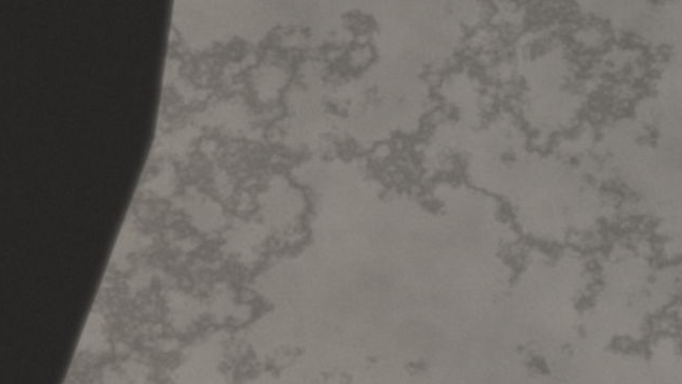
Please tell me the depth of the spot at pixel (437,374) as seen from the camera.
1616 millimetres.
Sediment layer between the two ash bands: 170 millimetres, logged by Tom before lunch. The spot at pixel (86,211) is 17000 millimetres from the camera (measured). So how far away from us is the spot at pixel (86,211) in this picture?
It looks closer to 274 millimetres, so I'd double-check that 17000 millimetres.
